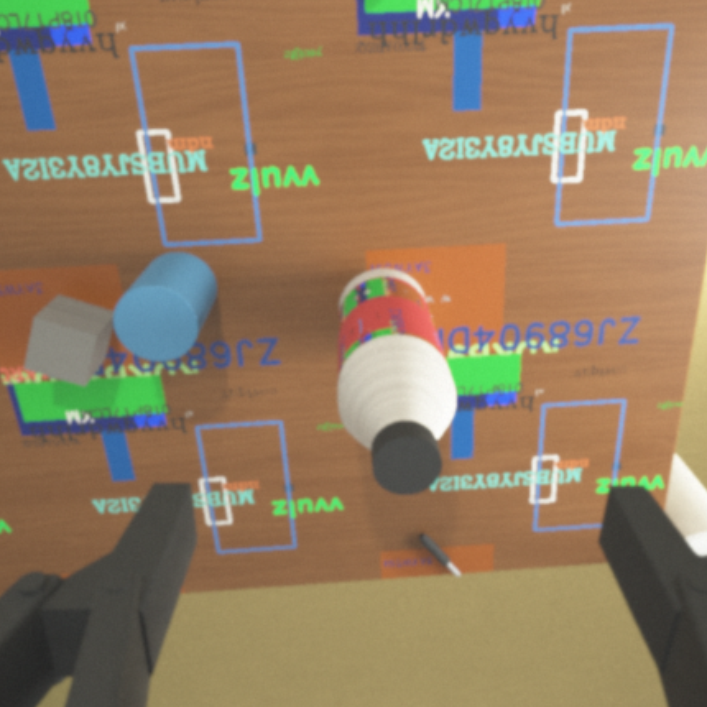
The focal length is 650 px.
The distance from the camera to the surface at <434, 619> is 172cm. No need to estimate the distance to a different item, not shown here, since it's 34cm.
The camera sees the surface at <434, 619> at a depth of 172cm.
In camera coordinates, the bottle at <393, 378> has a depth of 34cm.
